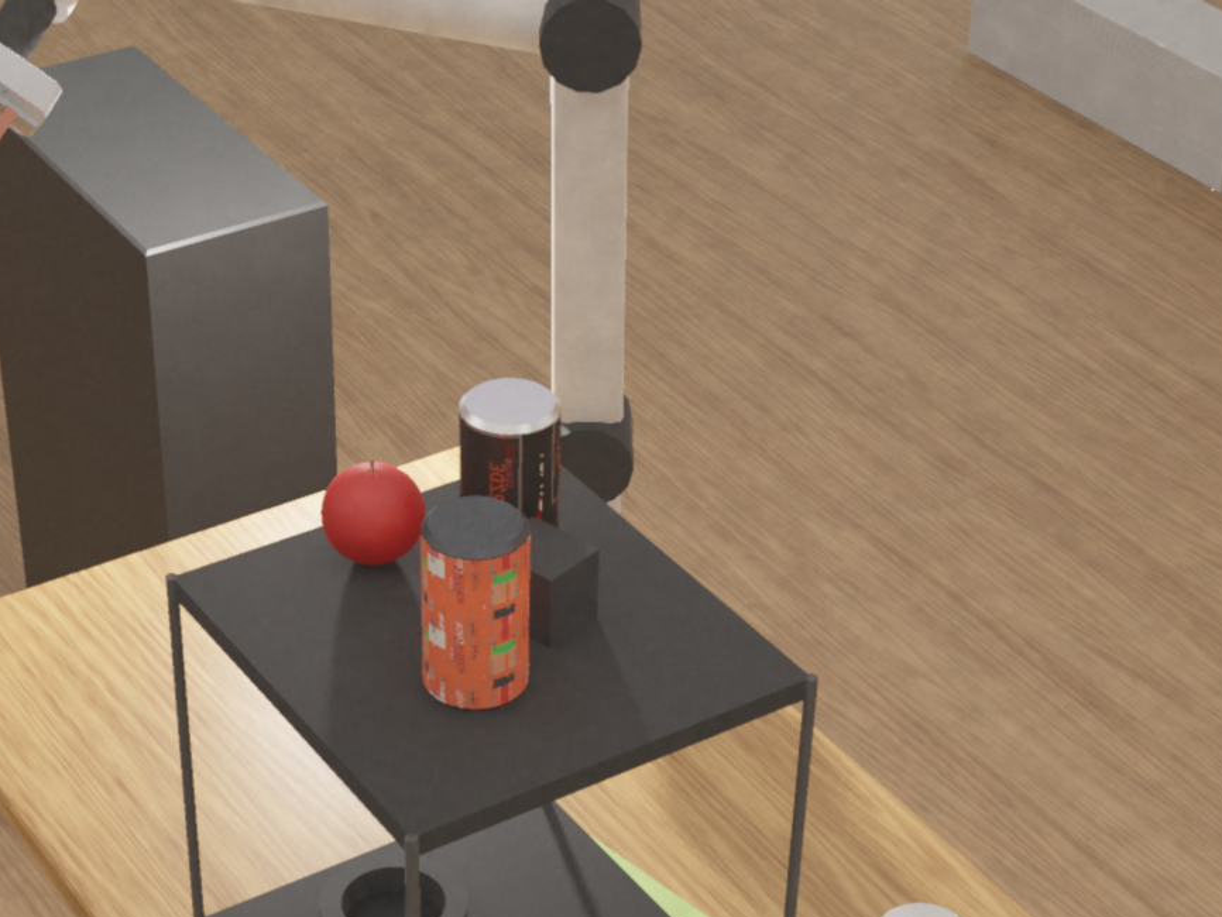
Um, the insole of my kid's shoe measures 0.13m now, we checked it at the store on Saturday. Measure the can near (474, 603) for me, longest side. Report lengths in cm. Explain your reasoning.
Depth ~ 168.9 cm
Edges: (475, 497), (475, 710)
Size in the image = 710 - 497 = 213 px
Focal length ~ 2750 px
True size = depth * size in the image / focal length = 168.9 * 213 / 2750 = 13.1 cm
